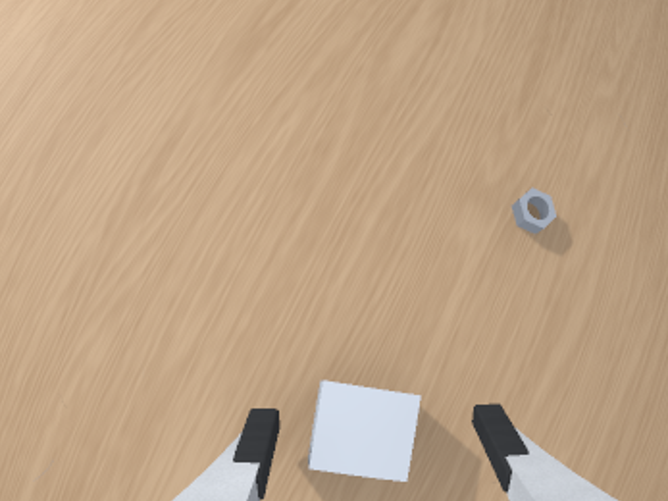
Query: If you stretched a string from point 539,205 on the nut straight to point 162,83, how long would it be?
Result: 17.6 centimeters
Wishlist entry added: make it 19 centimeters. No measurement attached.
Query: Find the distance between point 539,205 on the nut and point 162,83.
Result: 17.6 centimeters
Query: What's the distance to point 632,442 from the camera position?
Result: 17.3 centimeters
